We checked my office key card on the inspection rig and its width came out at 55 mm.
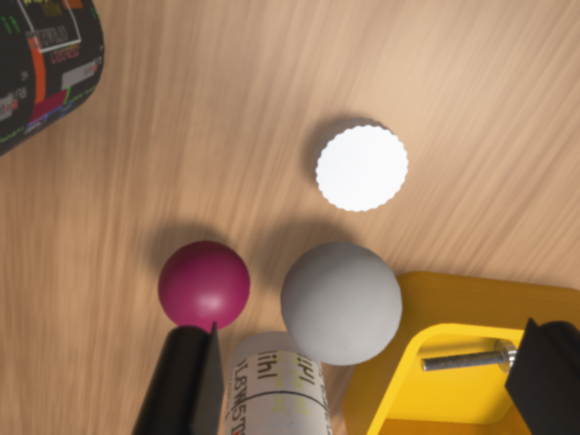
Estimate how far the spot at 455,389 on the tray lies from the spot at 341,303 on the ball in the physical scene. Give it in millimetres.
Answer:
163
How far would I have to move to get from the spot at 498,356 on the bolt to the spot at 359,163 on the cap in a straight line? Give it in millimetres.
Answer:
157
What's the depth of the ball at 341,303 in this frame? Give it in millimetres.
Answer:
159
